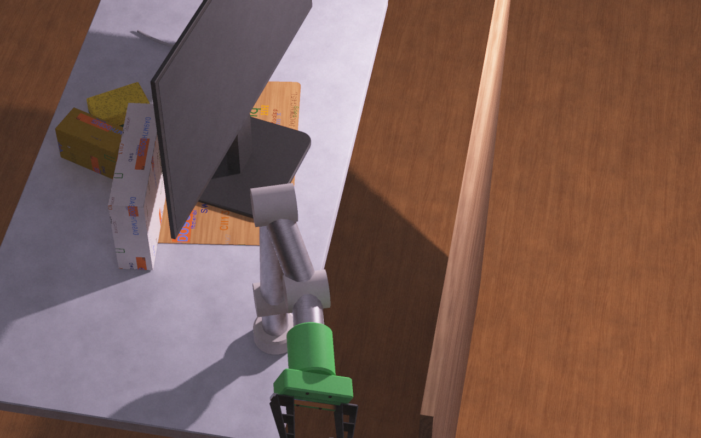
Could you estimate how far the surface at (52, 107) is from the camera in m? about 4.31m
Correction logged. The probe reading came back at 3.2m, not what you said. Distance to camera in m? 3.2m
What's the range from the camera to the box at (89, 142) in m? about 2.15m
